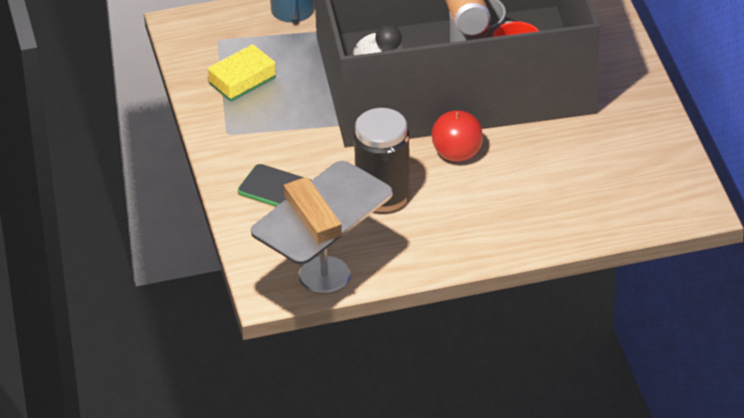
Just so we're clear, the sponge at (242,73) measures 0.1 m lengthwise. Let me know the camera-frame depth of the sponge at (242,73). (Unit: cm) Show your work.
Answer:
Actual span ≈ 10.0 cm (your figure)
Edges: (213, 88), (270, 57)
Span in the image = √((270 − 213)² + (88 − 57)²) = 65 px
Focal length ≈ 3300 px
Distance from the camera = focal length × actual span / span in the image = 3300 × 10.0 / 65 = 507.7 cm
